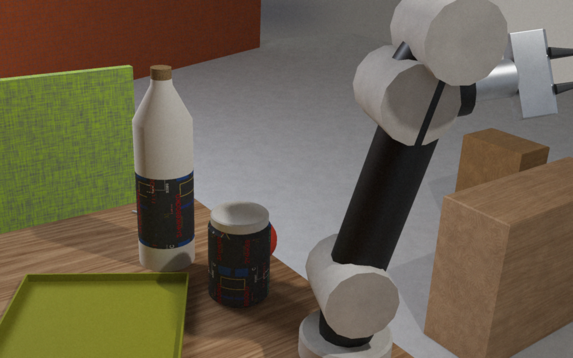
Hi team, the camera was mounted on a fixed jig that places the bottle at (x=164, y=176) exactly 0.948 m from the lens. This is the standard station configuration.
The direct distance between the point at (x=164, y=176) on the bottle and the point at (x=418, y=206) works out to 2.108 m.
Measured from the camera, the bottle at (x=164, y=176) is 0.948 m away.
